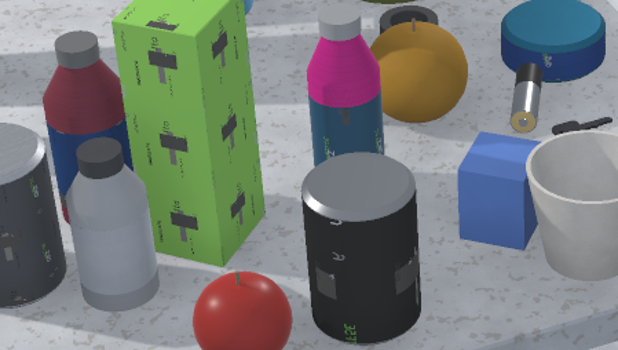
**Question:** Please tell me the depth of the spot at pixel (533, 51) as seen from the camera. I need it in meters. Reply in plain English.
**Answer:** The camera is separated from the spot at pixel (533, 51) by 1.45 m.

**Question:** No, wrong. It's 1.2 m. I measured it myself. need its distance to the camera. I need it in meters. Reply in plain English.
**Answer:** In camera coordinates, the spot at pixel (533, 51) has a depth of 1.2 m.

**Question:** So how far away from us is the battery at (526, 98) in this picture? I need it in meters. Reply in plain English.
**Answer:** The z-distance from the camera to the battery at (526, 98) is 1.17 m.

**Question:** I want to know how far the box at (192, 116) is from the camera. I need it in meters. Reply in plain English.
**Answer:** Relative to the camera, the box at (192, 116) sits at a depth of 1.02 m.

